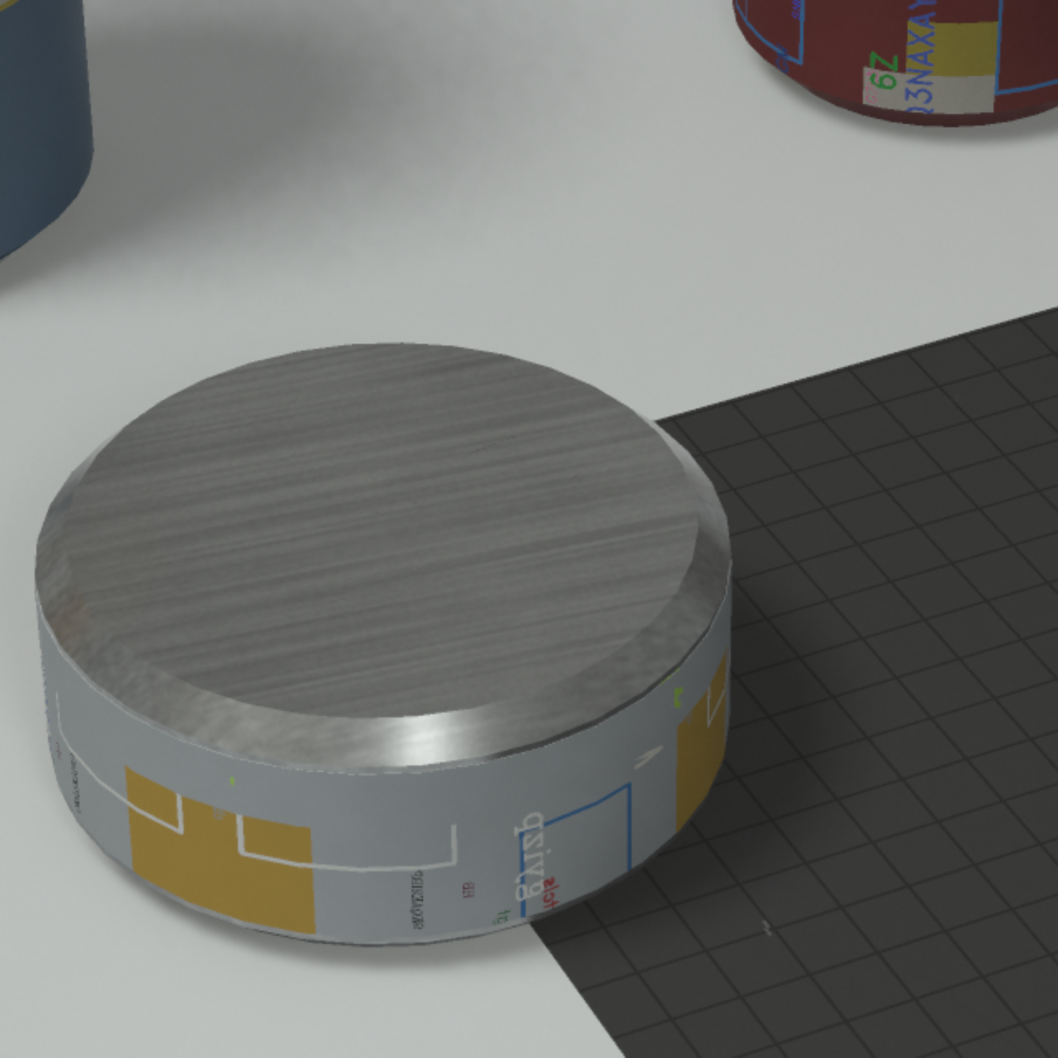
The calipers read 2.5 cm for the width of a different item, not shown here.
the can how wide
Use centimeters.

8.3

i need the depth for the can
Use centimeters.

57.9

